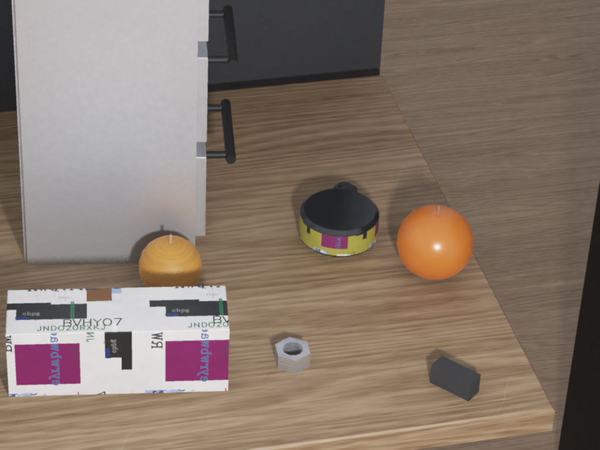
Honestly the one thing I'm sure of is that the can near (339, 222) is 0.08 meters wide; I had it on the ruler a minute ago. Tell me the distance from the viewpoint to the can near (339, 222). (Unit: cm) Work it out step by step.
Actual size ≈ 8.0 cm, as given
Opposite edges: (299, 219), (378, 225)
Apparent size = √((378 - 299)² + (225 - 219)²) = 79 px
Focal length ≈ 2040 px
Depth = focal length × actual size / apparent size = 2040 × 8.0 / 79 = 206.6 cm
